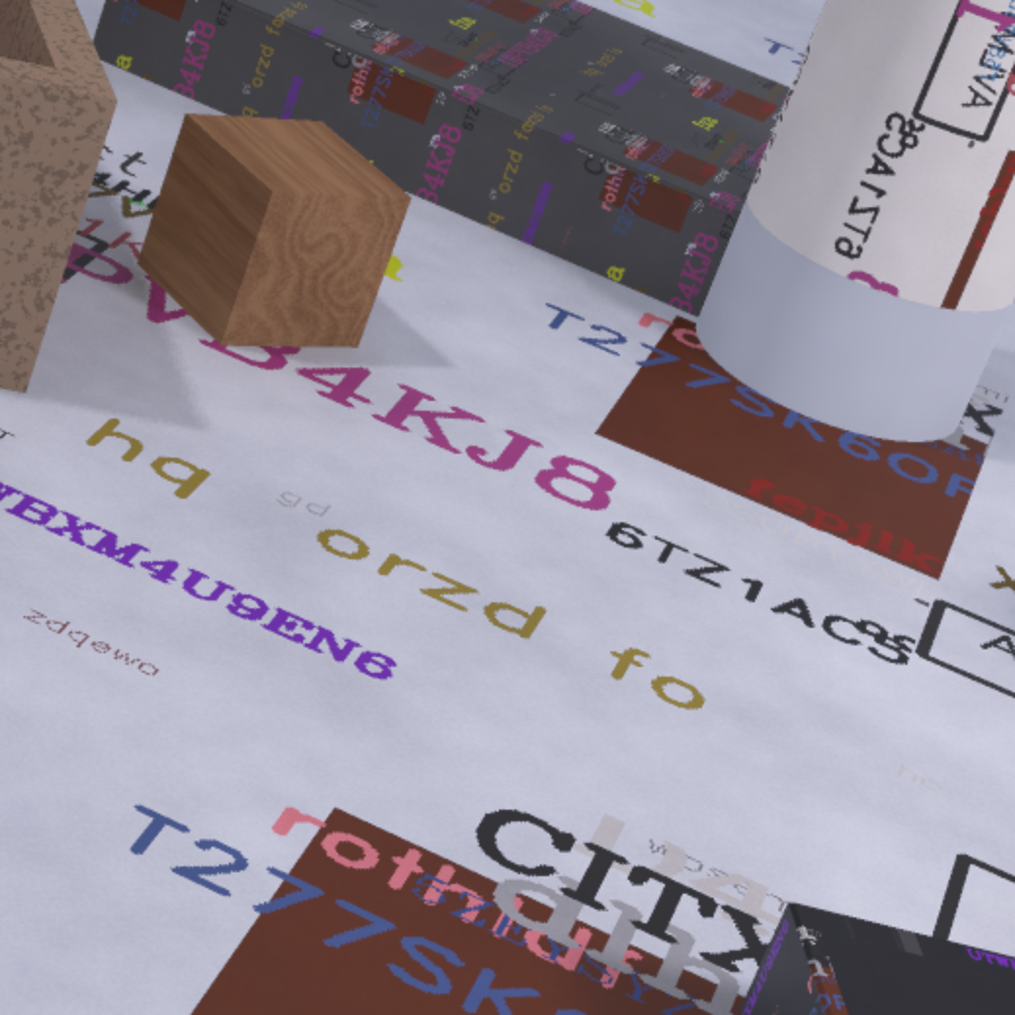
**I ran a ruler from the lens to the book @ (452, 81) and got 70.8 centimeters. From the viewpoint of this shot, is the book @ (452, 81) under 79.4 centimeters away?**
Yes.

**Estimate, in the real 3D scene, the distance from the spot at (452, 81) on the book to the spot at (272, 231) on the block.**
11.5 centimeters.

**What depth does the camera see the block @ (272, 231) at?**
60.8 centimeters.

